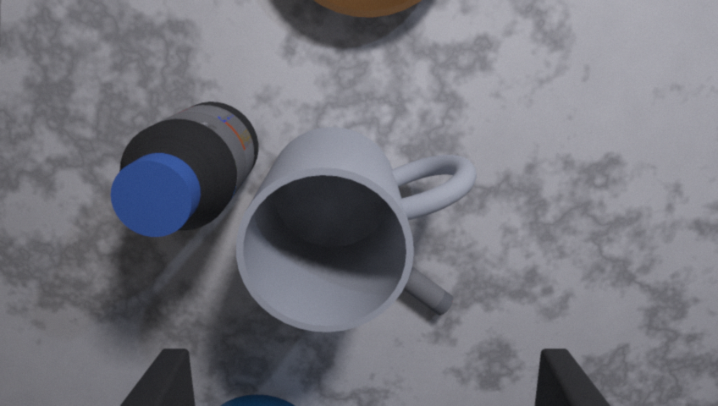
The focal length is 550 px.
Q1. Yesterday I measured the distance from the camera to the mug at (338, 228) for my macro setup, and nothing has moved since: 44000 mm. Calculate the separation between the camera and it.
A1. I think there's been a mix-up: it looks like 312 mm, not 44000 mm.

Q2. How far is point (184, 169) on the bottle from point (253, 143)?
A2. around 82 mm

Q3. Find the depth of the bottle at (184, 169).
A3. around 209 mm

